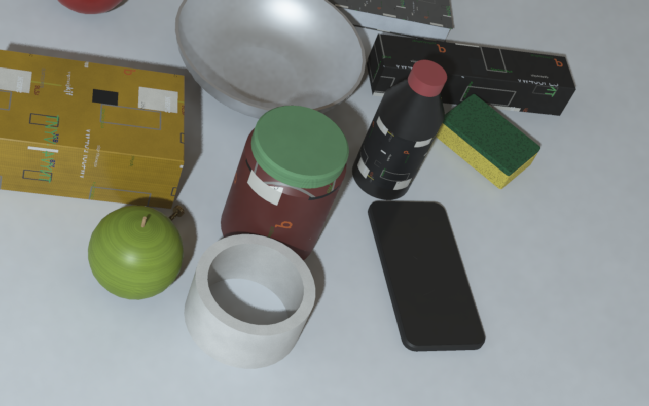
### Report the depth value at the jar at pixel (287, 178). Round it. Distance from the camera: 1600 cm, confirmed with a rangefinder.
1600 cm can't be right. It looks like about 91 cm.

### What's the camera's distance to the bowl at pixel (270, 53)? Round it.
116 cm

